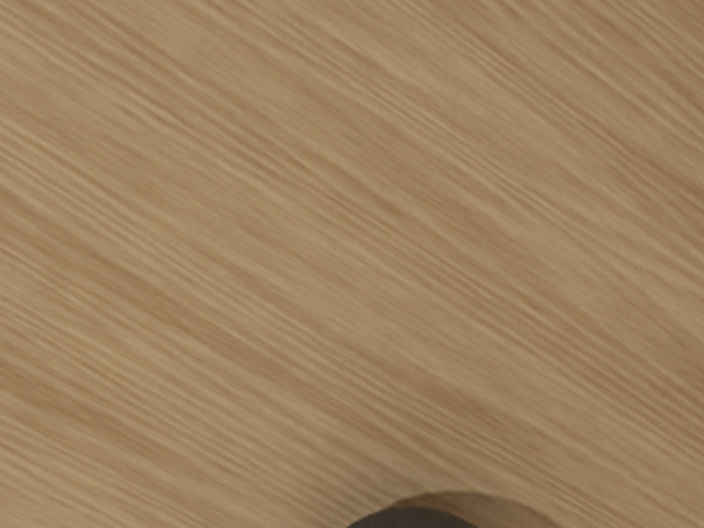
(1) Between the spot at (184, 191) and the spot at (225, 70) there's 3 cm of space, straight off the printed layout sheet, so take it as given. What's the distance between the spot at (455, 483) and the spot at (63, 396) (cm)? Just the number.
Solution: 10.6
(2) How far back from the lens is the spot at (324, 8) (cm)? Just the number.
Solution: 25.7
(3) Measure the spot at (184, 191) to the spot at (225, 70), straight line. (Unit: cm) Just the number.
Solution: 3
